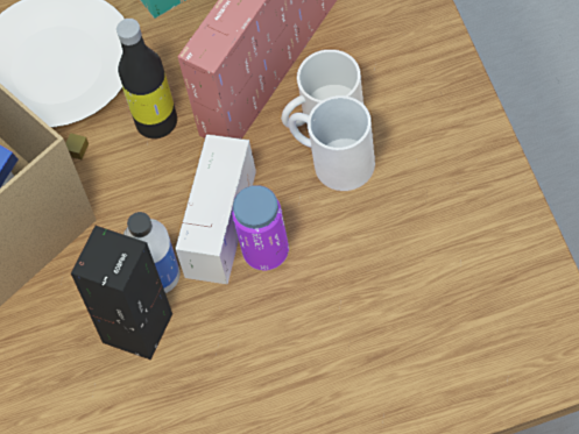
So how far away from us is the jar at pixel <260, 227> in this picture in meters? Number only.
2.21

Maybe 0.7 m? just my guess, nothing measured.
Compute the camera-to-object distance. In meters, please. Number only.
2.21

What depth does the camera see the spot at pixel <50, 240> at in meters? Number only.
2.32

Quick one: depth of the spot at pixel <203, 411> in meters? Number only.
2.24

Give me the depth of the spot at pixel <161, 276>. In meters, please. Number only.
2.27

